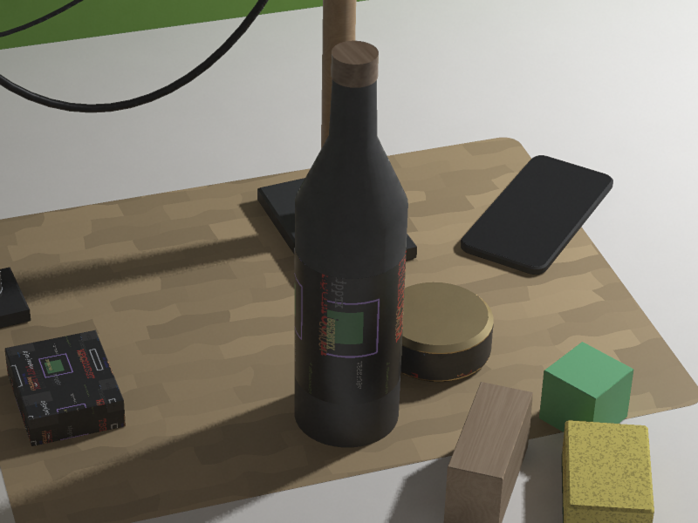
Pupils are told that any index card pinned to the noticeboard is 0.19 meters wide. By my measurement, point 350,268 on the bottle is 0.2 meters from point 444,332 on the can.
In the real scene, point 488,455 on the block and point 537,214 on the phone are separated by 0.42 meters, point to point.
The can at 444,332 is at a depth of 1.68 meters.
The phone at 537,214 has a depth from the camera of 1.89 meters.
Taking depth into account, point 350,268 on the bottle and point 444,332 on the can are 0.2 meters apart.
